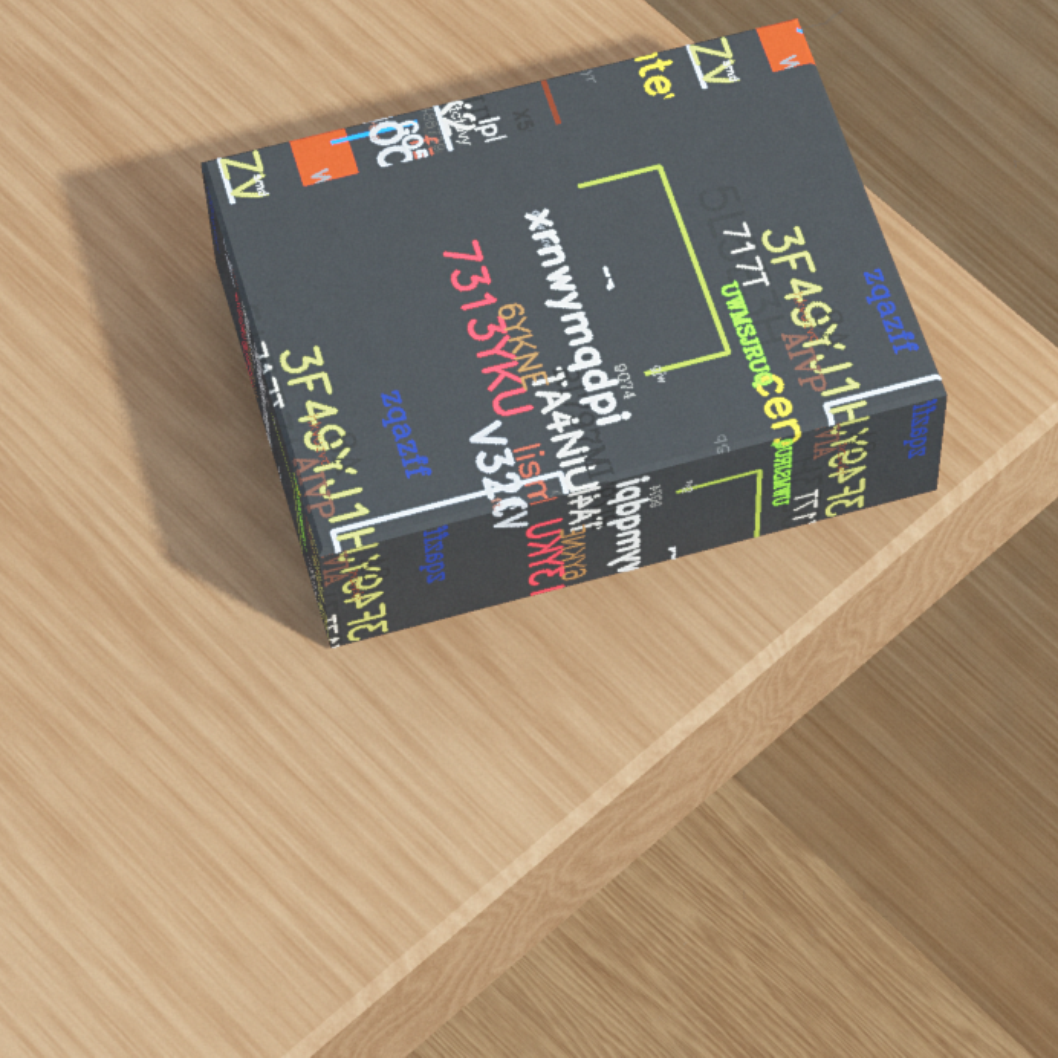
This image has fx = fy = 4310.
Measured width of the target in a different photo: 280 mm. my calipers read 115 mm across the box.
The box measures 115 mm across.
